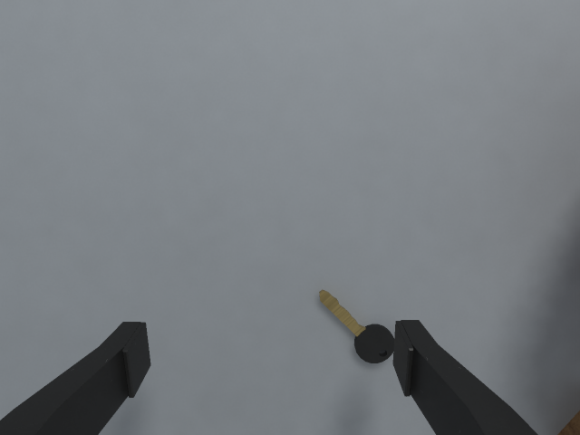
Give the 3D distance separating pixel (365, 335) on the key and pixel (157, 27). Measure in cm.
~16.7 cm
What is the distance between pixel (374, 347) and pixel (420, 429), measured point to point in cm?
approx 5.5 cm
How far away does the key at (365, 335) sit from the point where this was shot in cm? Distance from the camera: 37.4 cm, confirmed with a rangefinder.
Based on your figure, 37.4 cm.
